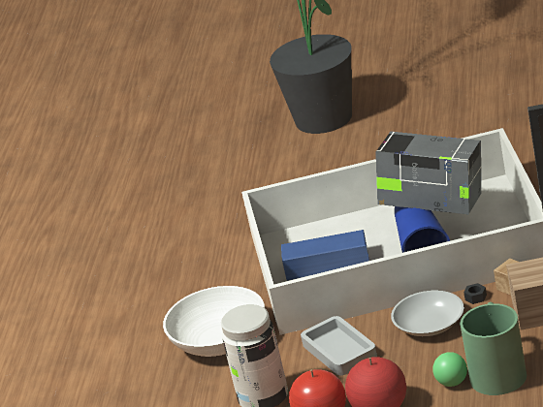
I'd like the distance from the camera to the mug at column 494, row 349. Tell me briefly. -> The depth is 8.6 ft.
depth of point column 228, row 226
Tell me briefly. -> That's 10.2 ft.
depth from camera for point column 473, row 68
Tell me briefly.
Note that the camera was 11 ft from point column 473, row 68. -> The camera is 11 ft from point column 473, row 68.
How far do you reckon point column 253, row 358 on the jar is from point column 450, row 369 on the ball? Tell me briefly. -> It comes to 0.8 ft.
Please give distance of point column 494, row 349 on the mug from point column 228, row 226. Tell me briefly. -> It comes to 2 ft.
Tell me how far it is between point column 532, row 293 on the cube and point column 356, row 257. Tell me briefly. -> 1 ft
